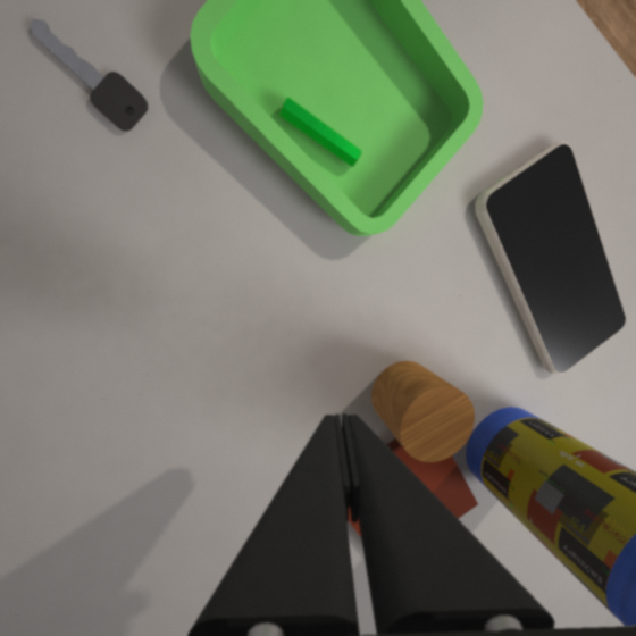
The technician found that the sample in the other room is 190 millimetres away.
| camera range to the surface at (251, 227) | 155 millimetres |
